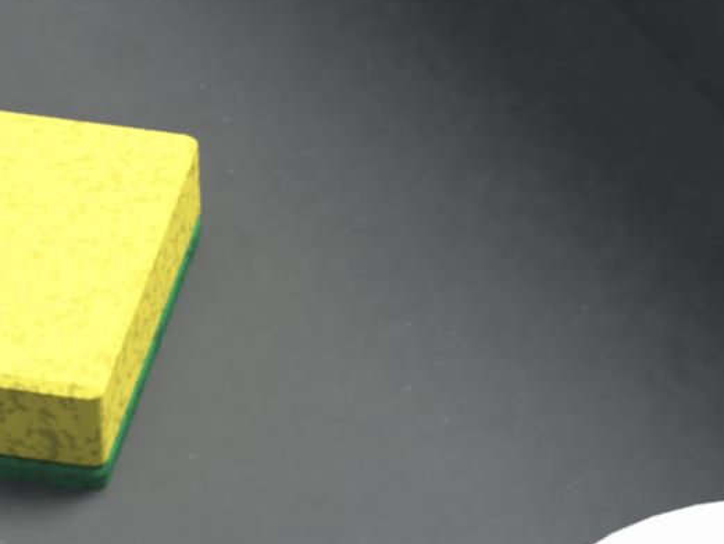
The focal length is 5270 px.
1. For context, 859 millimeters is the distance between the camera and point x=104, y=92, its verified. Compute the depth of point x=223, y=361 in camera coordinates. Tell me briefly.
Depth: 808 millimeters.
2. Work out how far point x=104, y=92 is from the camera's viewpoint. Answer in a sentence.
The camera is 859 millimeters from point x=104, y=92.
